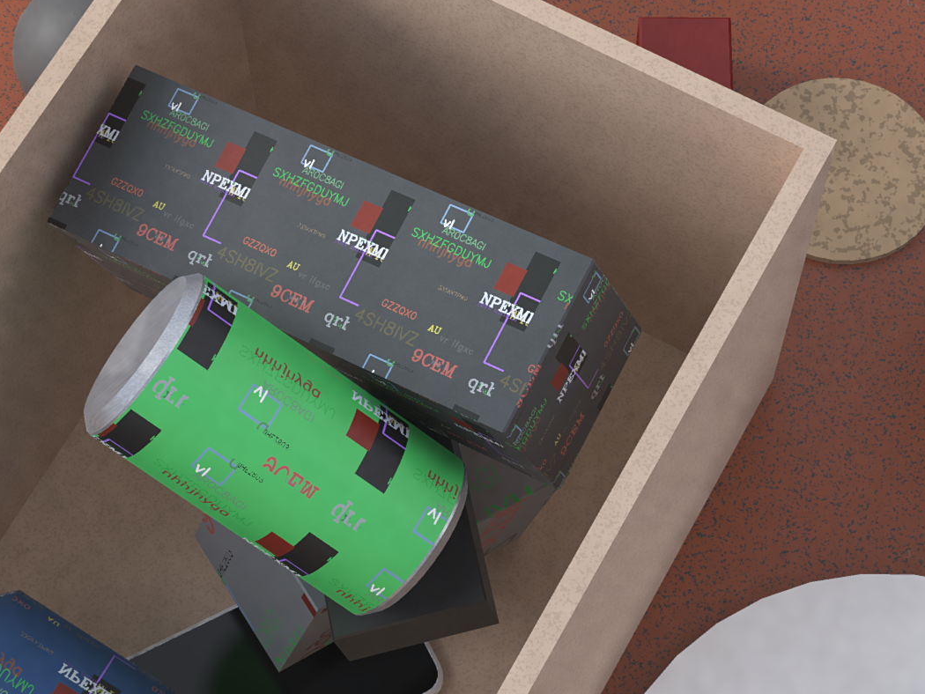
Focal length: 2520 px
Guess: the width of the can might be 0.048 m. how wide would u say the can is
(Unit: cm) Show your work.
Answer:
Distance ≈ 85.8 cm
Endpoints: (225, 526), (334, 369)
Span in the image = √((334 − 225)² + (526 − 369)²) = 191 px
Physical span = distance × span in the image ÷ focal length = 85.8 × 191 ÷ 2520 = 6.5 cm
